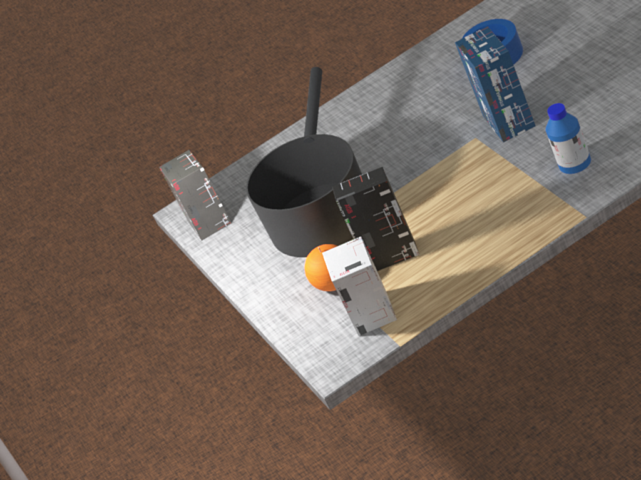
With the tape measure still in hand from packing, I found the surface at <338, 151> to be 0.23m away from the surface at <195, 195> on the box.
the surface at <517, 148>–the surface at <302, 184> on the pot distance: 0.34m
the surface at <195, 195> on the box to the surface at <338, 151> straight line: 0.23m
